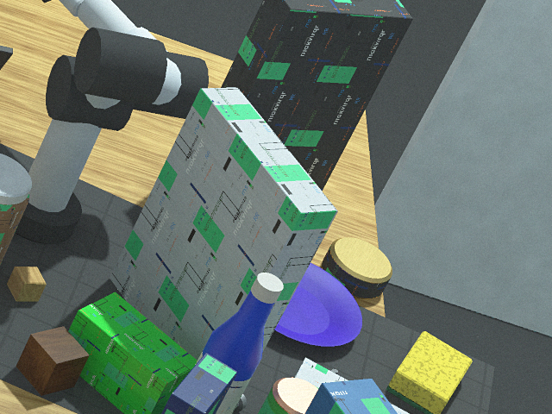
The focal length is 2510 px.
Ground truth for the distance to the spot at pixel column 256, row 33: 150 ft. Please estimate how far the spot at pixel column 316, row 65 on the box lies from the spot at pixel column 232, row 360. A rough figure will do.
2 ft.
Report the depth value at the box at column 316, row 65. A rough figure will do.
10 ft.
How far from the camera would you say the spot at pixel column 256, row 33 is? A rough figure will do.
It looks closer to 10 ft, so I'd double-check that 150 ft.
